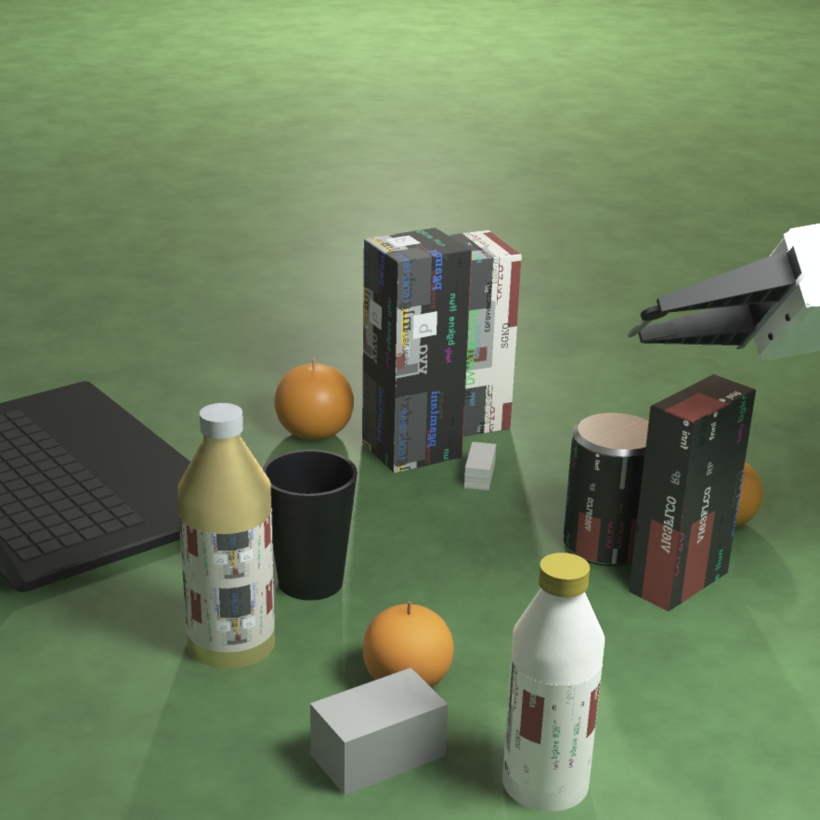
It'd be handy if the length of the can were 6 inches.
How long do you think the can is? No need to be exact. 5 inches.
